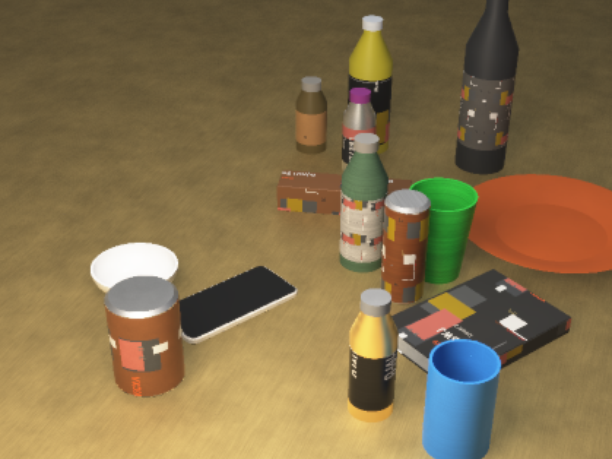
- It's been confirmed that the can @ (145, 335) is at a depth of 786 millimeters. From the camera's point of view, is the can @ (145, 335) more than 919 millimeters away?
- No
